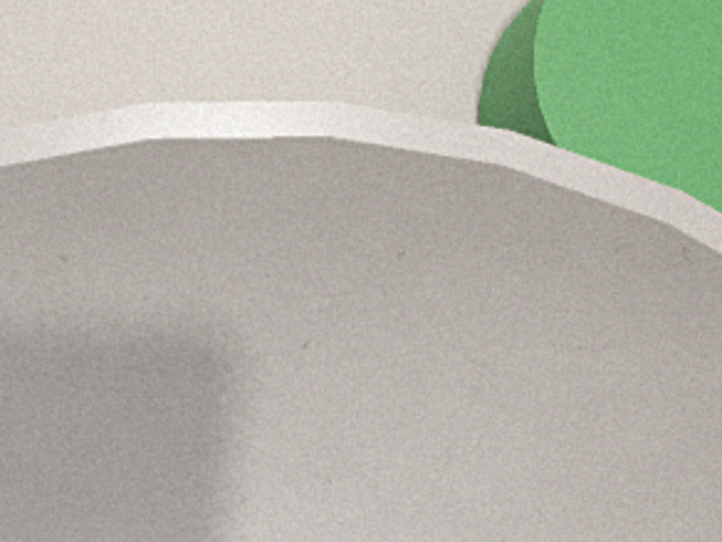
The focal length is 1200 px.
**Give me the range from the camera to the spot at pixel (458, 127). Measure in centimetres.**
10.7 cm

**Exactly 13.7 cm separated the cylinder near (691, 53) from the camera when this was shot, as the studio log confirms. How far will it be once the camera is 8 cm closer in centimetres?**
5.7 cm

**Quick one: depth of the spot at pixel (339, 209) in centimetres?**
11.4 cm

